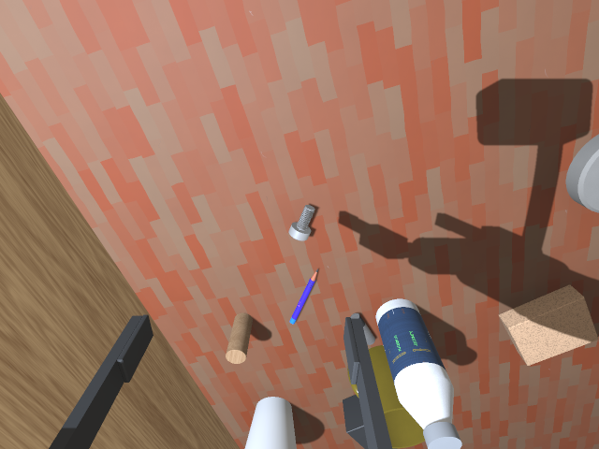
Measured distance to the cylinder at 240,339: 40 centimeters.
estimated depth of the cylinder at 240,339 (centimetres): 40
